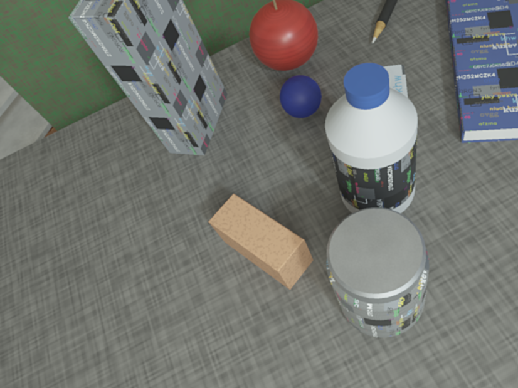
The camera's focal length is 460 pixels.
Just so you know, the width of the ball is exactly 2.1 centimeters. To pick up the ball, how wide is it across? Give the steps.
Real size ≈ 2.1 cm, as given
There's nothing to calculate: the width is 2.1 cm.
